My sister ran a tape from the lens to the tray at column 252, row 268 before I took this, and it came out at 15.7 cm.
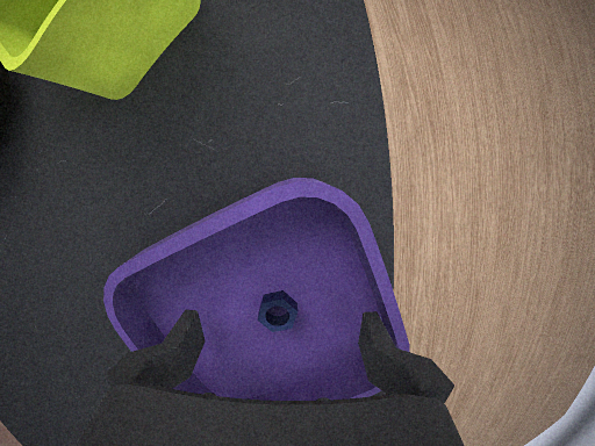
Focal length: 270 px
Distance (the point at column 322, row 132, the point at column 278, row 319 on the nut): 11.6 cm
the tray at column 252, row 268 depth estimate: 15.7 cm
